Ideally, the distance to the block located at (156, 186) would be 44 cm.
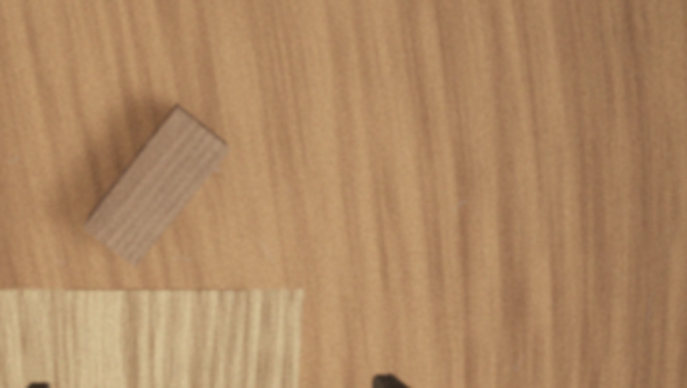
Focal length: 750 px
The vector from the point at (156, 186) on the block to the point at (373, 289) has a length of 9.7 cm.
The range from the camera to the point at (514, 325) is 31.3 cm.
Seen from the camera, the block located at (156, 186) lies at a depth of 24.6 cm.
